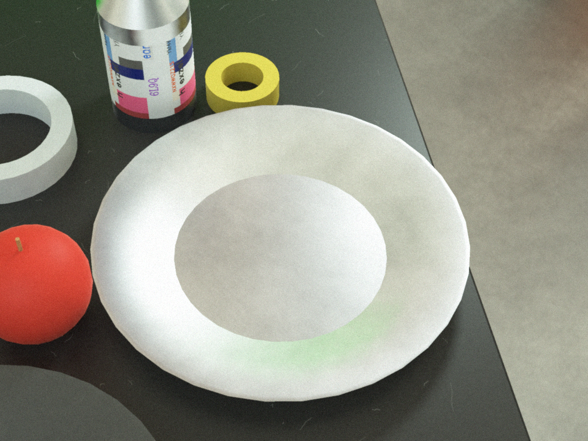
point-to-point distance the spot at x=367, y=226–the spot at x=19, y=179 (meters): 0.238
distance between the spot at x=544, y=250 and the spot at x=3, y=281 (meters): 1.434
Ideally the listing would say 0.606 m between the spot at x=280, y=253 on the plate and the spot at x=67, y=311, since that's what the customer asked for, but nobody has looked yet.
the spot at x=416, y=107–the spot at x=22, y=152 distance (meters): 1.462
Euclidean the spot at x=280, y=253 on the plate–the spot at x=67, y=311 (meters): 0.149
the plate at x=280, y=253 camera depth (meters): 0.661
